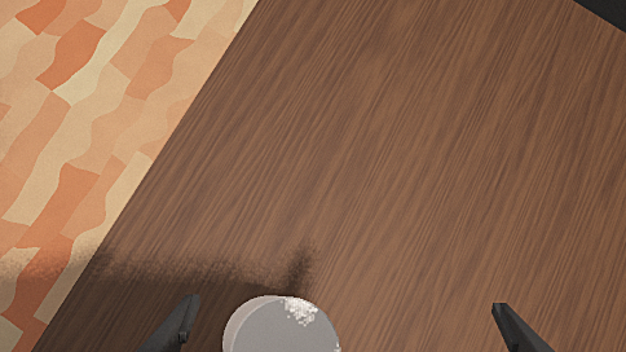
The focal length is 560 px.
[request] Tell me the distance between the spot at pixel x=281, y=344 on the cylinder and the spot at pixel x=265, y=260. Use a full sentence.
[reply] Measured point to point, the spot at pixel x=281, y=344 on the cylinder and the spot at pixel x=265, y=260 are 9cm apart.
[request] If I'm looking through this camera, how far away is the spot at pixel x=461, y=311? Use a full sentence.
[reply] The depth of the spot at pixel x=461, y=311 is 40.2cm.
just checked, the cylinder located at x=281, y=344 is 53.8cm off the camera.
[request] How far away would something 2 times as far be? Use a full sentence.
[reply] It works out to 107.6cm.
